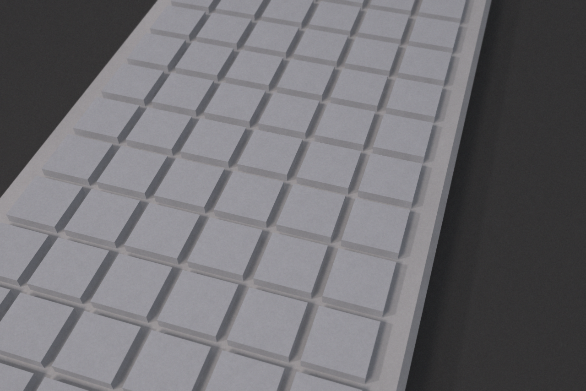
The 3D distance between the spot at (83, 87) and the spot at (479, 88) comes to 5.9 inches.
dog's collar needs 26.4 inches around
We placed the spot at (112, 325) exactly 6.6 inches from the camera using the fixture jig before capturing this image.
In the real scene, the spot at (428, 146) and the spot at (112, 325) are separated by 4.3 inches, point to point.
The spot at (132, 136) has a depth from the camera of 8.4 inches.
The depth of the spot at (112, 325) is 6.6 inches.
